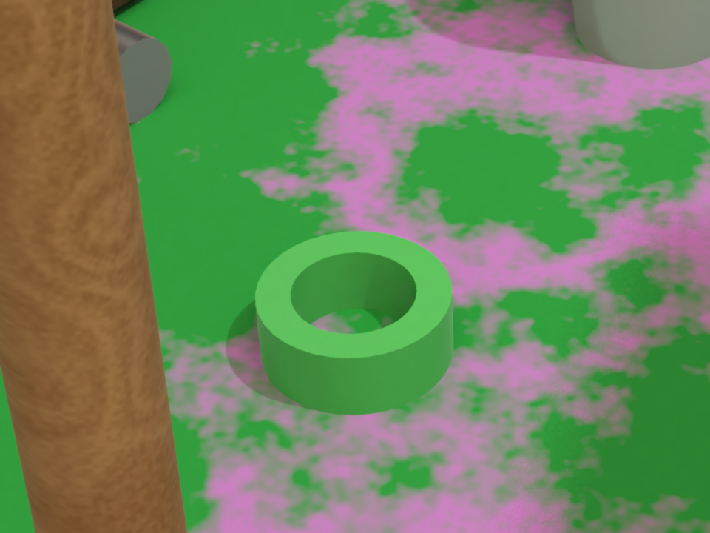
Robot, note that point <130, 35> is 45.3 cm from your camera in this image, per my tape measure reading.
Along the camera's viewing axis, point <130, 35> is 45.3 cm out.
